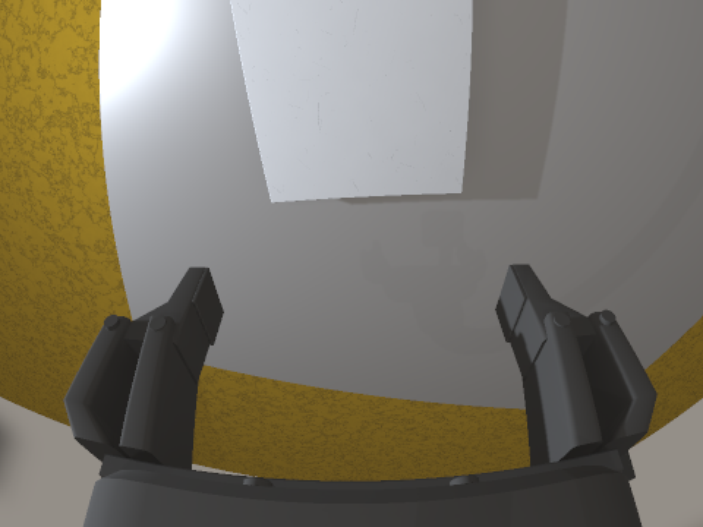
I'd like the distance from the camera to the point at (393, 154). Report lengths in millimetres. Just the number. 360
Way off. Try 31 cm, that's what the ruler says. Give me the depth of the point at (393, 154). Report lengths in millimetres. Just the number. 310
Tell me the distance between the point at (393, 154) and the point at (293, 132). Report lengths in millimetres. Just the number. 83
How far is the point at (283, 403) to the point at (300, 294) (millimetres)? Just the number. 1909
